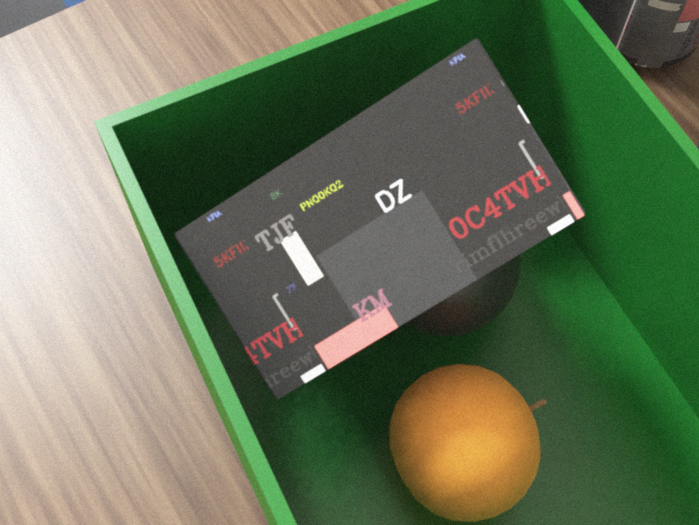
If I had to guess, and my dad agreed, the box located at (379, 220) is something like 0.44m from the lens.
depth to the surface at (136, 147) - 0.37m.
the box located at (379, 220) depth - 0.33m.
